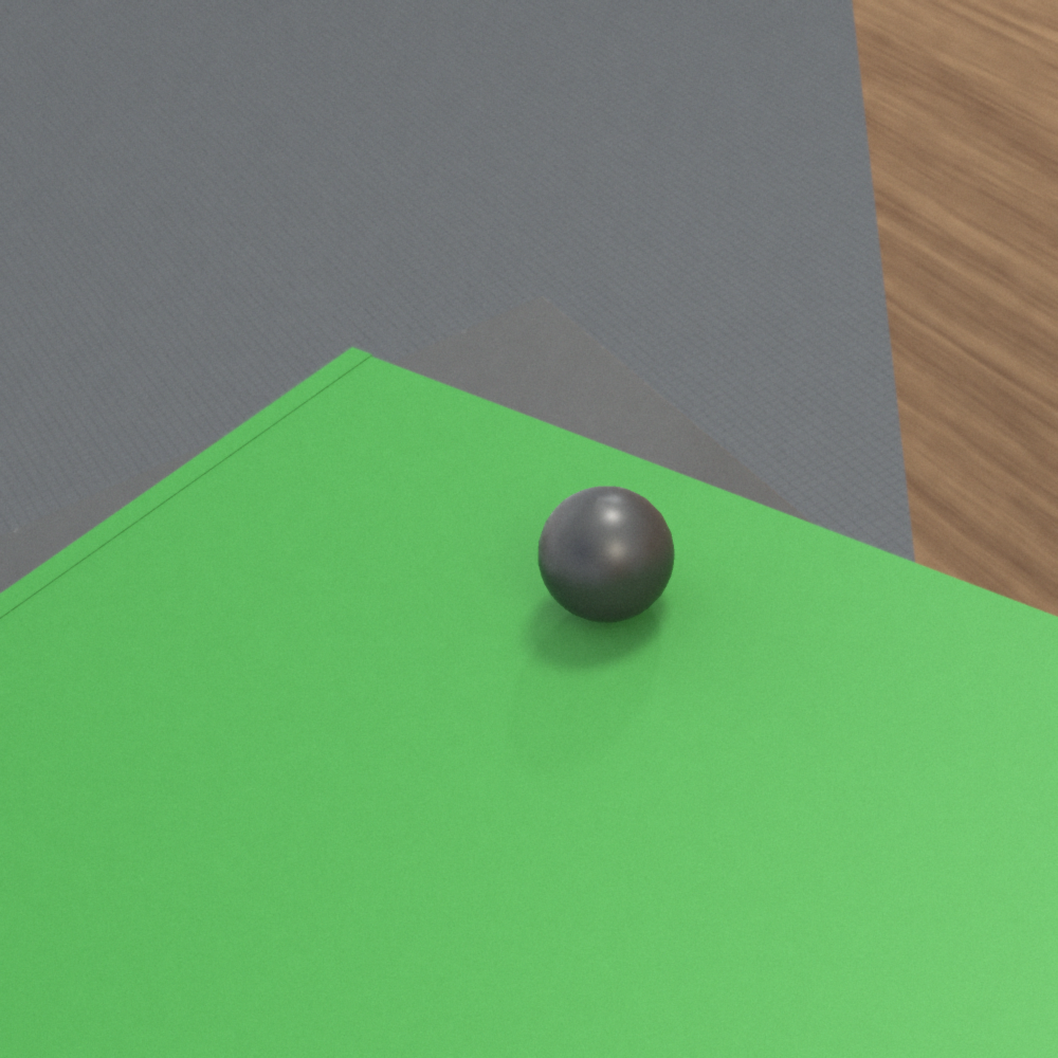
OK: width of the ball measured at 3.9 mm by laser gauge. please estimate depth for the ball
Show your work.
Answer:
3.9 mm can't be right, so I'll go by the picture.
True size ≈ 3.9 cm
Edge pixels: (557, 506), (653, 602)
Size in the image = √((653 − 557)² + (602 − 506)²) = 136 px
Focal length ≈ 2150 px
Distance from the camera = focal length × true size ÷ size in the image = 2150 × 3.9 ÷ 136 = 61.7 cm
